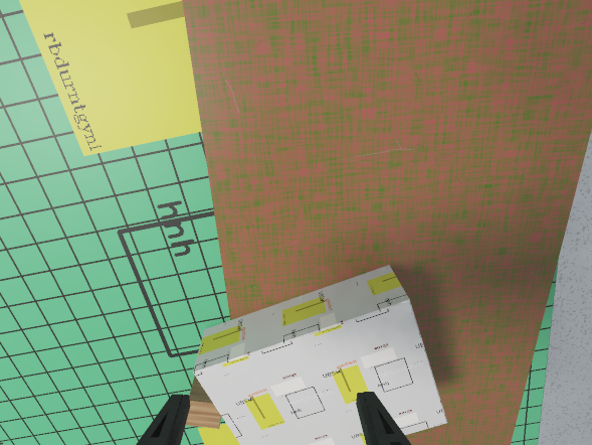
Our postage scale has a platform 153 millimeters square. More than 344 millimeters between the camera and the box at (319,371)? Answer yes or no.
no
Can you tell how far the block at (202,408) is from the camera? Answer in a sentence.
It's 253 millimeters away.
